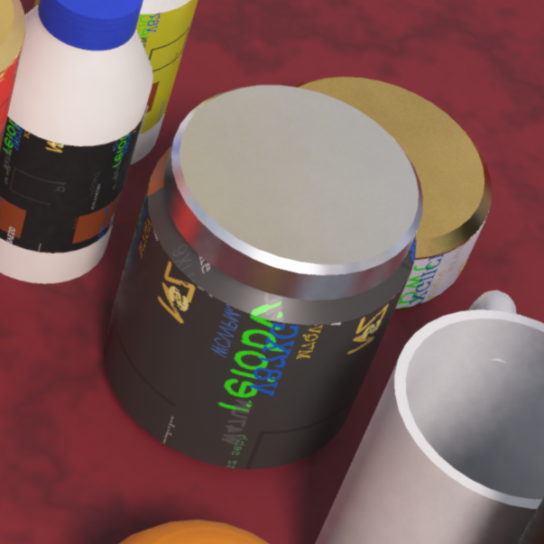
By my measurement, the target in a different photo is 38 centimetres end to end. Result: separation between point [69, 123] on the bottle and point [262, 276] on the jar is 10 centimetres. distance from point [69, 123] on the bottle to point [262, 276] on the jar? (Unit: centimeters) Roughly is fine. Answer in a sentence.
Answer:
It's 10 centimetres, as stated.
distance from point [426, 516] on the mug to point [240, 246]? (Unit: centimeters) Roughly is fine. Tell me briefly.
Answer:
11 centimetres
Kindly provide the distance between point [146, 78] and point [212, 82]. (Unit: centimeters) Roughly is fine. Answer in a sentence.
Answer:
I get 15 centimetres.
